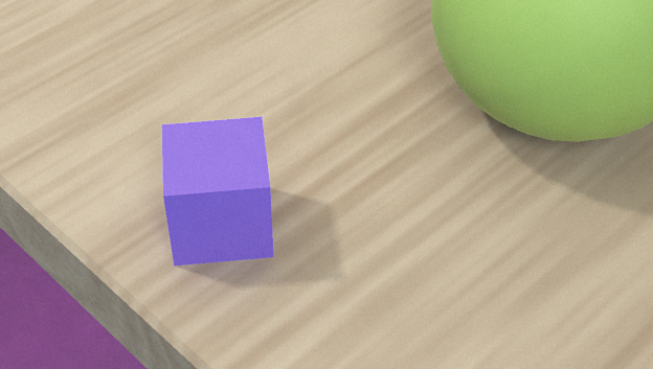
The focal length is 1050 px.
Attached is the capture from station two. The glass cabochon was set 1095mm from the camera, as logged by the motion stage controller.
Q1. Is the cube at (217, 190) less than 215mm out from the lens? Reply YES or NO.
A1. NO.

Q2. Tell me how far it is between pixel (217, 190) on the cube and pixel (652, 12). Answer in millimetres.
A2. 116mm.

